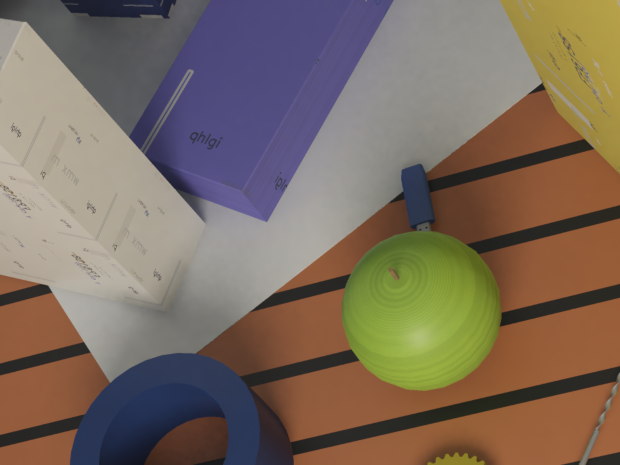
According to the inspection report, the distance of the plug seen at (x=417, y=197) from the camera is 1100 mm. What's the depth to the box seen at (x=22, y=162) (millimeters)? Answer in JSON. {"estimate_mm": 990}
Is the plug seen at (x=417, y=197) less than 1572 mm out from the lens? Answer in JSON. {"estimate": true}
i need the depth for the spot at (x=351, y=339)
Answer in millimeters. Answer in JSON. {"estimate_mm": 1014}
